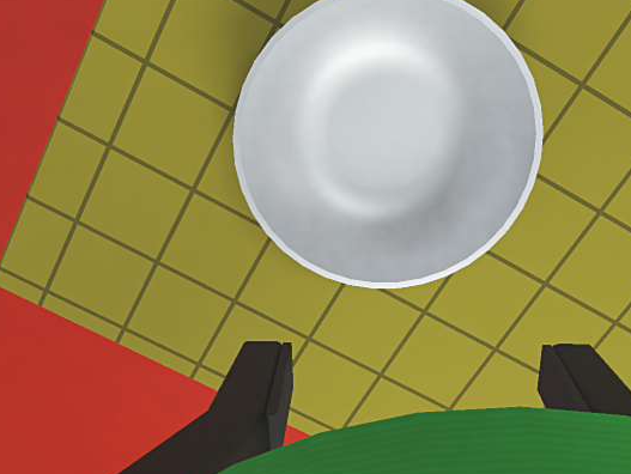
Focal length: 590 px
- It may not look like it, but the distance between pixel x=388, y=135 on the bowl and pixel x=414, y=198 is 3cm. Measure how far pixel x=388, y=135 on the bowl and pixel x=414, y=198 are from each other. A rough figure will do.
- 3cm
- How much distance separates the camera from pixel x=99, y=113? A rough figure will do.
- 25cm
